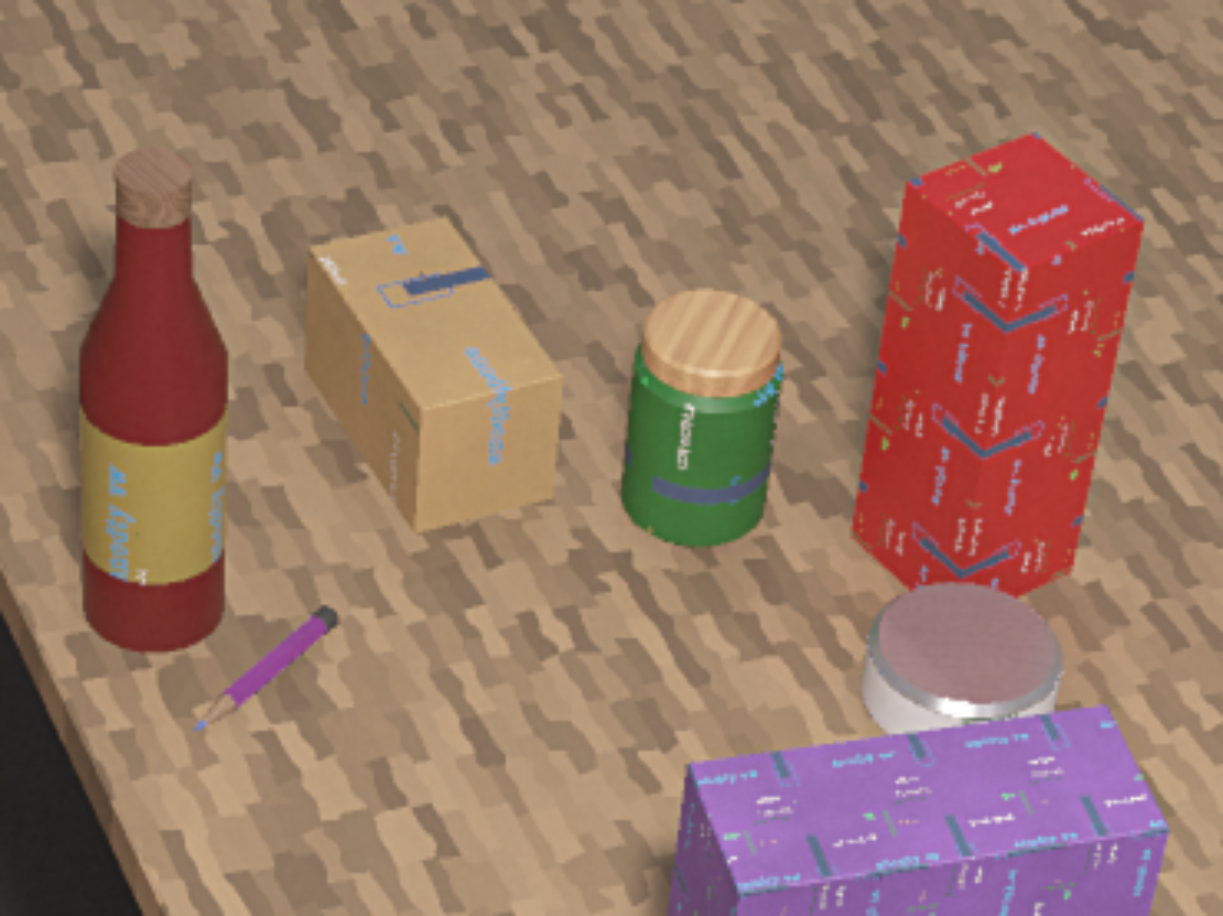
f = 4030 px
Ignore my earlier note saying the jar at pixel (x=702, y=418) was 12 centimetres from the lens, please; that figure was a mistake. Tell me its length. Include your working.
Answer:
Depth ≈ 178.6 cm
Edge pixels: (685, 543), (718, 293)
Apparent size = sqrt((718 - 685)^2 + (543 - 293)^2) = 252 px
Actual size = depth * apparent size / focal length = 178.6 * 252 / 4030 = 11.2 cm
